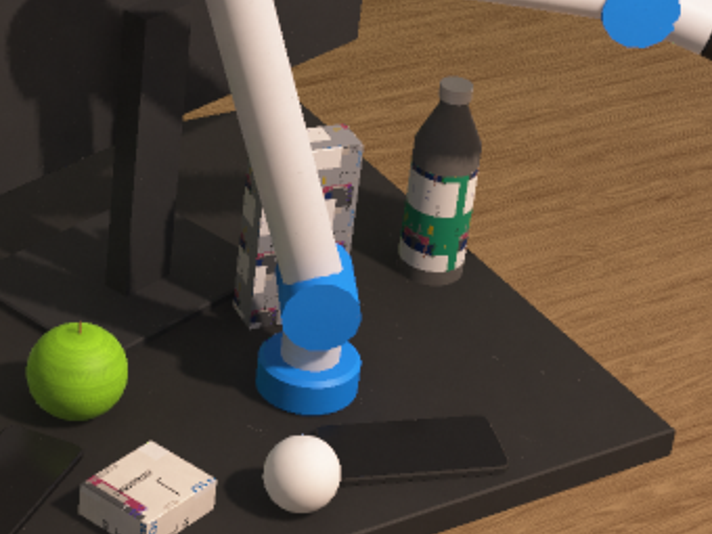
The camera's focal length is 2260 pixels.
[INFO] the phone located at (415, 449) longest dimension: 0.14 meters.
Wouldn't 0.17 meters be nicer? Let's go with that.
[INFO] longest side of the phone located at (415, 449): 0.14 meters.
